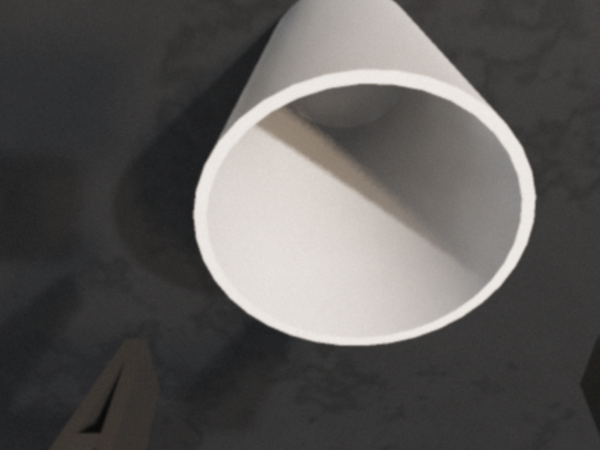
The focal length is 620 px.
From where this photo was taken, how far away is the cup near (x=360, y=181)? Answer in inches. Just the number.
8.9
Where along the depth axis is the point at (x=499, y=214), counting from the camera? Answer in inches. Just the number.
6.5
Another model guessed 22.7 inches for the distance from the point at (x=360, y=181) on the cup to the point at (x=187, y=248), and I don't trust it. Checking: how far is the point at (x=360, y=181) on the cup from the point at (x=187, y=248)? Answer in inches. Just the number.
4.2
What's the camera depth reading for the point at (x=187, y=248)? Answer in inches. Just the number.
11.7
